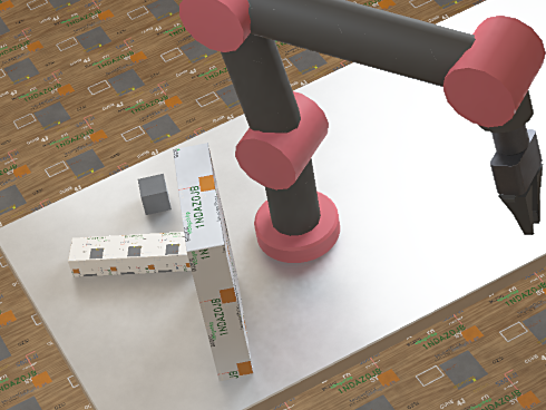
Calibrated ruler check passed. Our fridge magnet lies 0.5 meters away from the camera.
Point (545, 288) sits 3.4 meters from the camera.
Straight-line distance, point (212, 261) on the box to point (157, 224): 0.4 meters.
